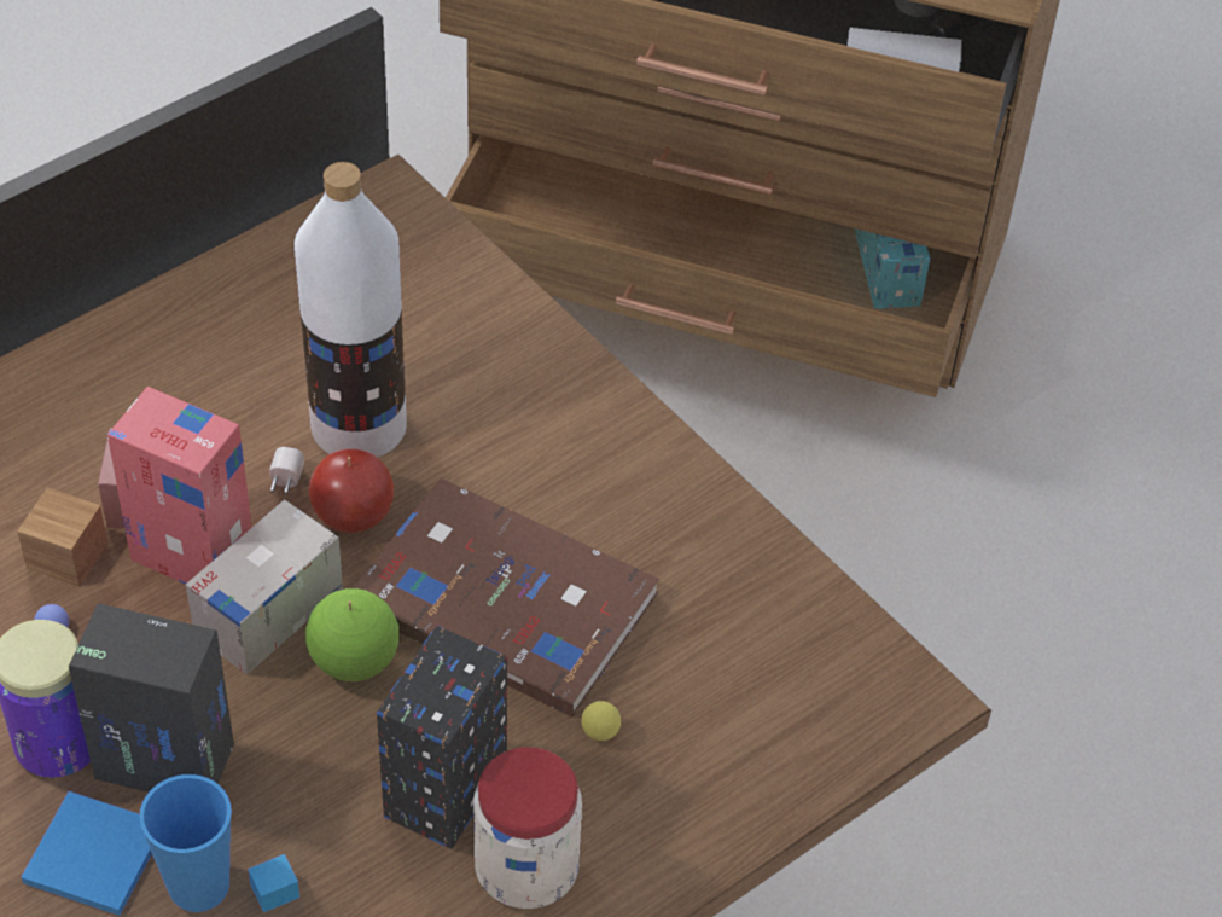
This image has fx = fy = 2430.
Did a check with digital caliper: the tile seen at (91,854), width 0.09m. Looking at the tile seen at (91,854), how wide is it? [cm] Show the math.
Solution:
Physical span ≈ 9.0 cm (from the question)
There's nothing to calculate: the width is 9.0 cm.
